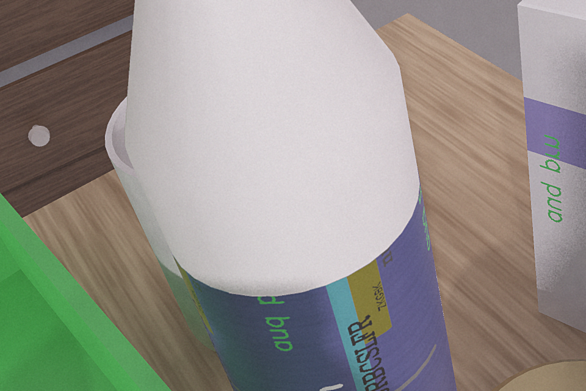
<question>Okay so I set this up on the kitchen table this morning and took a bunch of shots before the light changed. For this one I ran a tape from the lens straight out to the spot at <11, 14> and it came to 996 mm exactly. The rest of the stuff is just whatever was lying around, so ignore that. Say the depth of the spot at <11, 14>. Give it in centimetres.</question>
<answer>99.6 centimetres, as you mentioned.</answer>
